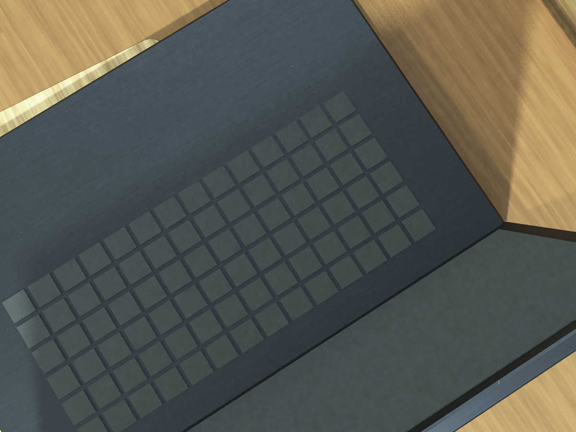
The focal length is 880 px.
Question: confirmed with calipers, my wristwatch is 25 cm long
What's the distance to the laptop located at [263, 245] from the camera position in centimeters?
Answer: about 57.1 cm

